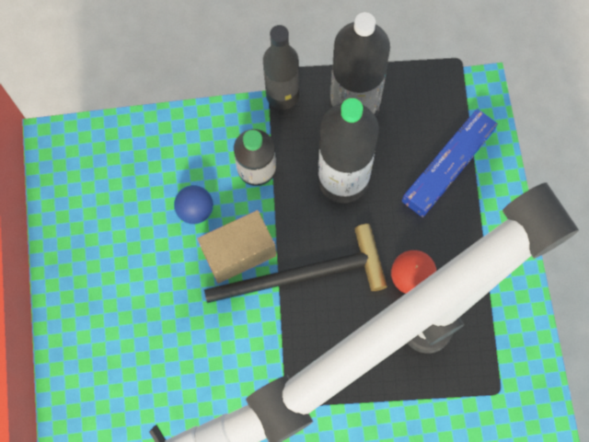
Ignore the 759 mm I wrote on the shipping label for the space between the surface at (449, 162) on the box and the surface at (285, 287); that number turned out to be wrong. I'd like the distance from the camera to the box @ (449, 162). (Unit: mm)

Looks like 1642 mm.

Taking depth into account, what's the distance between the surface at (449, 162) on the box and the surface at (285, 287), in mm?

Just about 352 mm.

